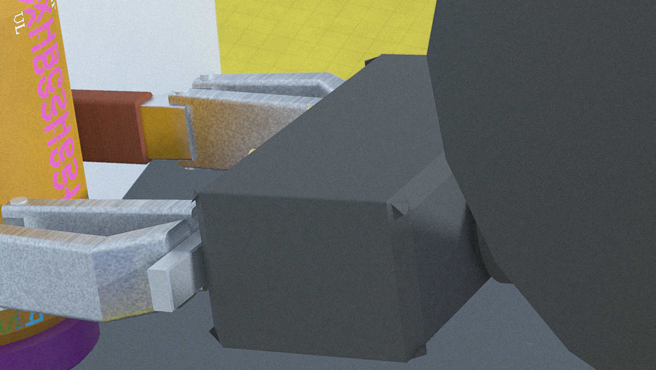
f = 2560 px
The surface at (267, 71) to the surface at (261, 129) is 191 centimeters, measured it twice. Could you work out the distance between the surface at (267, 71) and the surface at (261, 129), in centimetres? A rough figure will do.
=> 191
